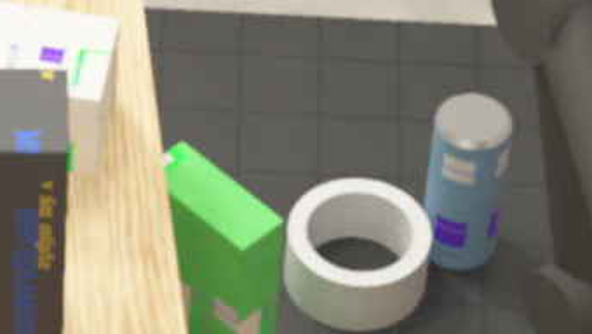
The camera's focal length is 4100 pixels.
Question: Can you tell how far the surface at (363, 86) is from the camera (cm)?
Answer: Approx. 304 centimetres.

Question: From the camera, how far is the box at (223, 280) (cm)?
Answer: Approx. 272 centimetres.

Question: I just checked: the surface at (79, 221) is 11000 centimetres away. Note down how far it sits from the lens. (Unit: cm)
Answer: About 252 centimetres, going by the photo. Is 11000 centimetres a typo?

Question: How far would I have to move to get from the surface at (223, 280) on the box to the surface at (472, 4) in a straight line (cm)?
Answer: Approx. 134 centimetres.

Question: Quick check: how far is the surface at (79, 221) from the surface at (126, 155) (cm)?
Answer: Approx. 6 centimetres.

